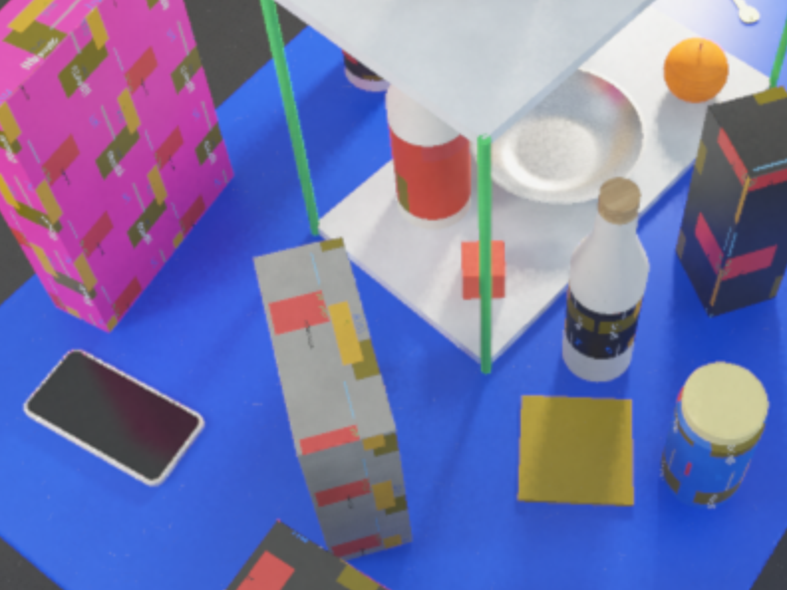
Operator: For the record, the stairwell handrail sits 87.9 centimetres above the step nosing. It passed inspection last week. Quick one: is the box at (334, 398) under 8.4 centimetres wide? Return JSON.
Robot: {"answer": true}
